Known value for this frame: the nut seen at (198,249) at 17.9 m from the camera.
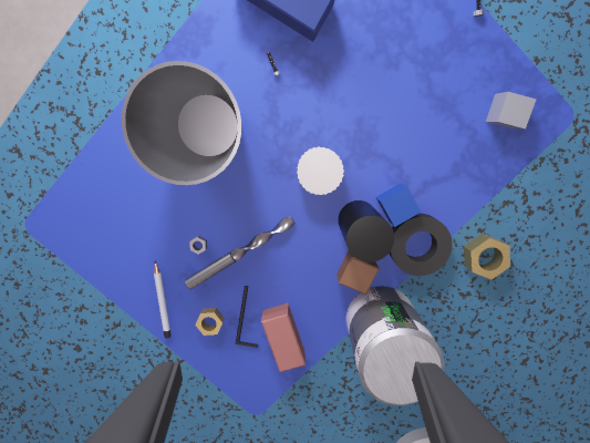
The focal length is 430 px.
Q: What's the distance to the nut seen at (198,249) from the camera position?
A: 17.9 m can't be right. It looks like about 17.9 in.
